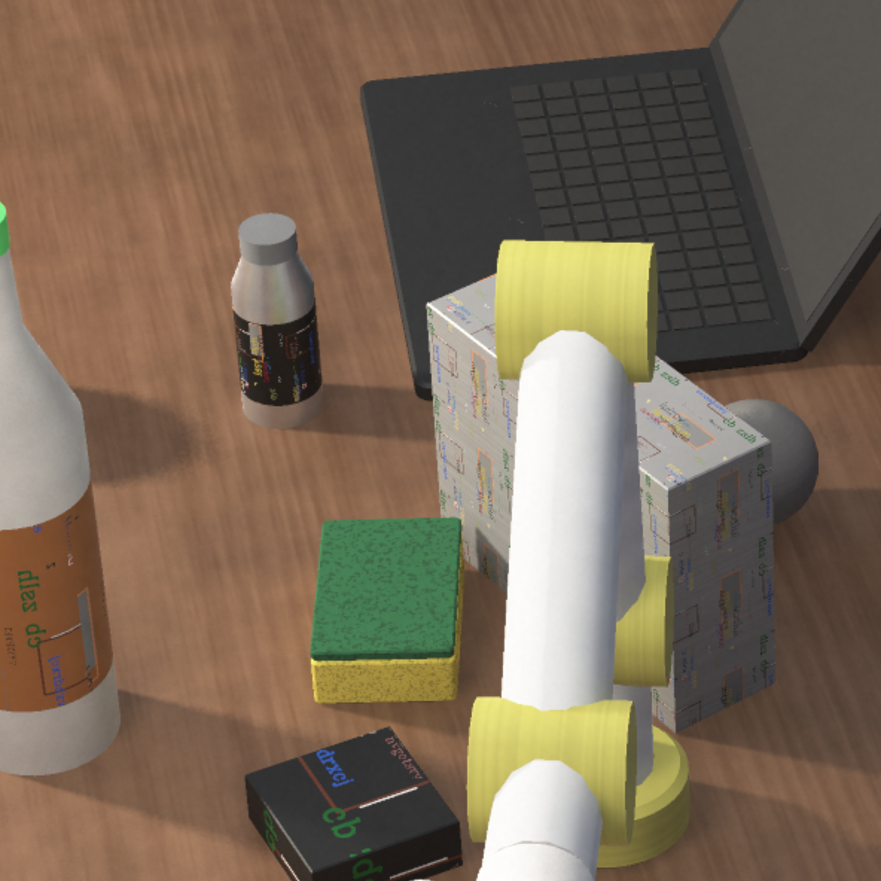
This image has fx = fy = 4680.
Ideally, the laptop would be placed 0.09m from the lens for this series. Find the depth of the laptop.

2.7m

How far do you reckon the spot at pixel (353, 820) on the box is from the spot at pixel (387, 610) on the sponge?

0.15m

